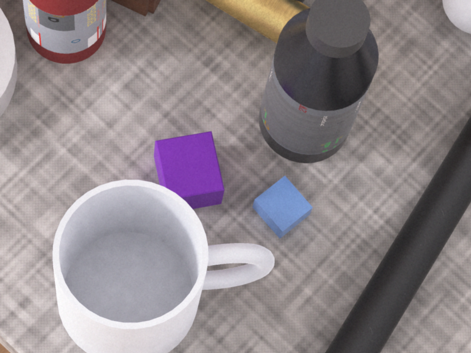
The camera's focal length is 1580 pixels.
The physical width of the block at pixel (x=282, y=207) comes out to 0.025 m.
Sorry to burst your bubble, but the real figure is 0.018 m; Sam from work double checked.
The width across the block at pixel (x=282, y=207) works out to 0.018 m.
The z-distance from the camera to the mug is 0.617 m.
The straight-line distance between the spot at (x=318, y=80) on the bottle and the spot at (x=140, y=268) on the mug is 0.11 m.
